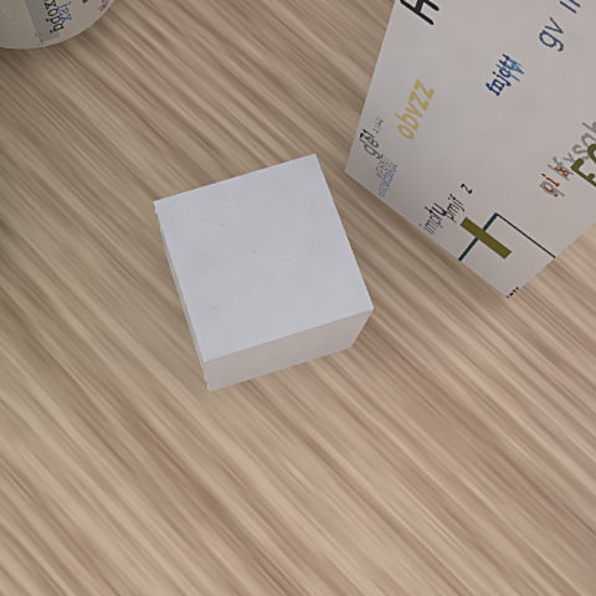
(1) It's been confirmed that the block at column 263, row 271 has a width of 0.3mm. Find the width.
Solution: It looks closer to 46mm, so I'd double-check that 0.3mm.
